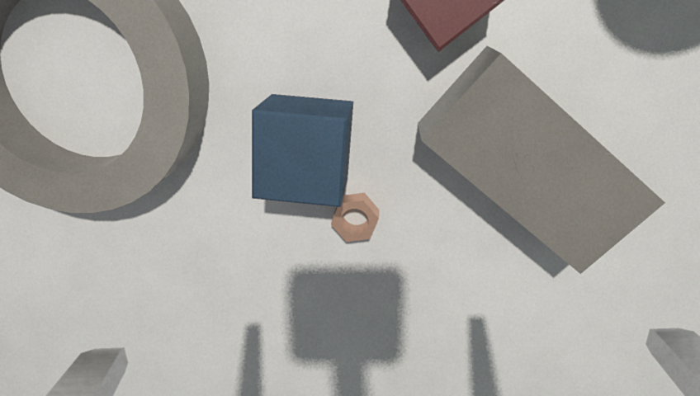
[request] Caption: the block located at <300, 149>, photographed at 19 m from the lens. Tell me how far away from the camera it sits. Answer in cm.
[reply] That 19 m doesn't fit this picture. I'd estimate 19 cm.
